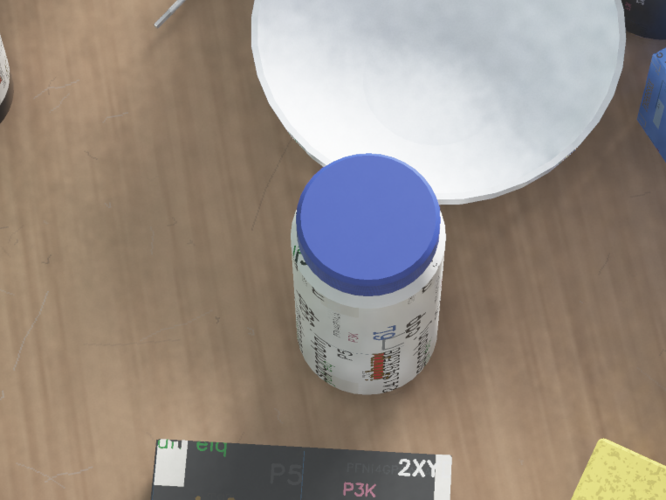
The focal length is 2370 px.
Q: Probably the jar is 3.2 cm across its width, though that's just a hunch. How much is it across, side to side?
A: My estimate is 6.1 cm.
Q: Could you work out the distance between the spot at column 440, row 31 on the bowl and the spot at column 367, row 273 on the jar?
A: About 22.1 cm apart.
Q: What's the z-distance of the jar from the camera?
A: 94.9 cm, roughly.
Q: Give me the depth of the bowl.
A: The bowl sits about 113.8 cm away.
